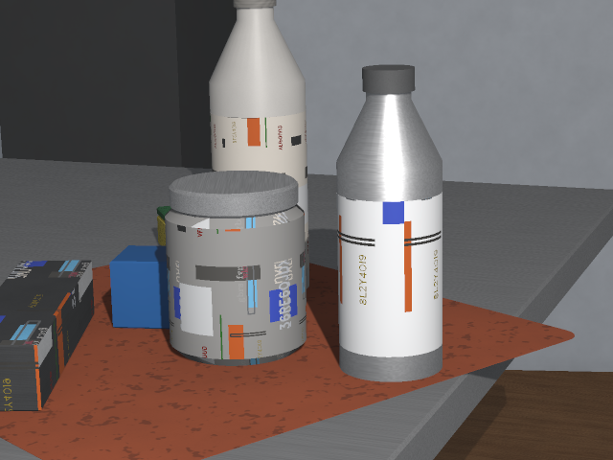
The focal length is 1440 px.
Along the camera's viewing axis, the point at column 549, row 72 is 311.4 centimeters out.
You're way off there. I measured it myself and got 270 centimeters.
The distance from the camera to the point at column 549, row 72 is 270 centimeters.
